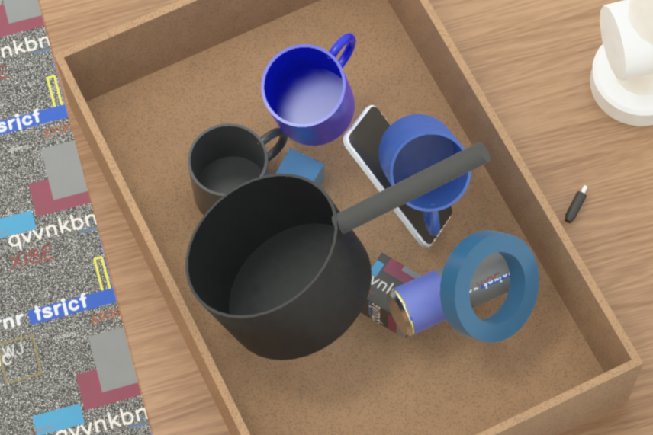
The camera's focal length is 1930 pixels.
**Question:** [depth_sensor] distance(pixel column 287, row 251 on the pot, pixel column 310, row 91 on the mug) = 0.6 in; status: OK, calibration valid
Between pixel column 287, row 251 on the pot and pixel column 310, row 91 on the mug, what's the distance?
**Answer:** 0.6 in can't be right. It looks like about 0.6 ft.

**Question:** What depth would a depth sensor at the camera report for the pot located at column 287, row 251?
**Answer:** 6.7 ft

